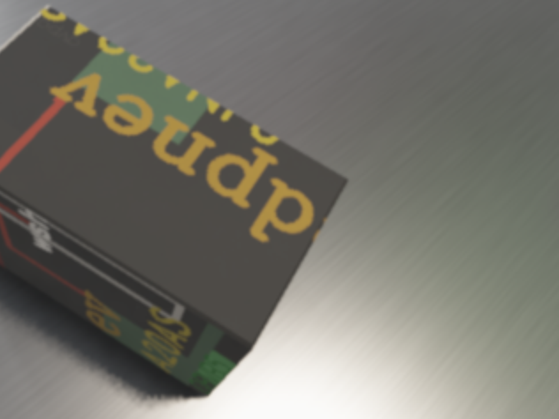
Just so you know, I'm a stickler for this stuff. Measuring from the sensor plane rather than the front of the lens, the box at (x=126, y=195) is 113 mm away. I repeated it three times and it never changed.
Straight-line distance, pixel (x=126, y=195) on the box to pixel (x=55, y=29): 47 mm.
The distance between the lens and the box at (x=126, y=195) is 113 mm.
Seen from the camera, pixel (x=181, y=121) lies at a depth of 126 mm.
